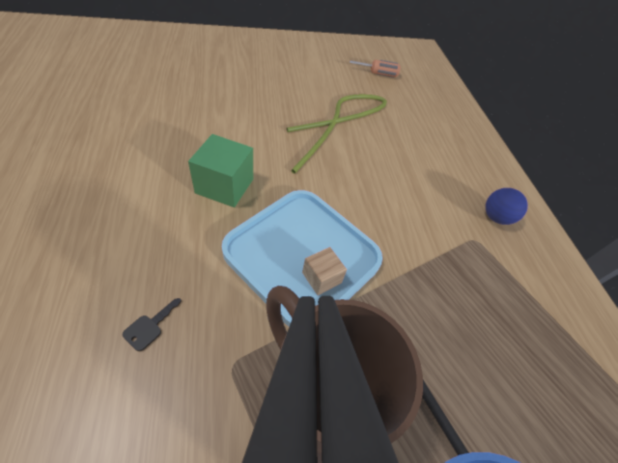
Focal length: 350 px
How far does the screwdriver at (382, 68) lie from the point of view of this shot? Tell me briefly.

About 0.528 m from the camera.

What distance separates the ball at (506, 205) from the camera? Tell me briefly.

Depth: 0.358 m.

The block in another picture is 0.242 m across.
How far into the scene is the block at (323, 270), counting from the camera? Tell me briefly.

0.289 m from the camera.

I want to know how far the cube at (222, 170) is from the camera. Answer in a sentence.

That's 0.322 m.

